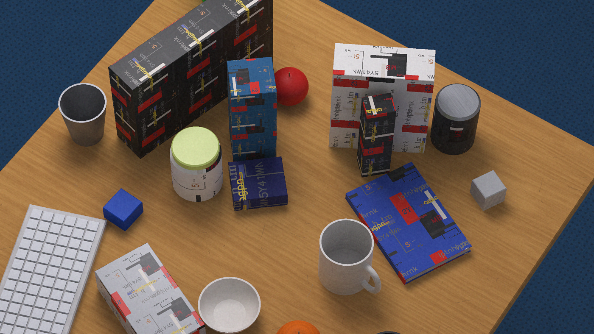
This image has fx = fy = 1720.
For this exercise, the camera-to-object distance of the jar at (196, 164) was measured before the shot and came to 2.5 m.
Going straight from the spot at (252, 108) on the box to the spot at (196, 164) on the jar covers 0.1 m.
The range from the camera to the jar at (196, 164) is 2.5 m.
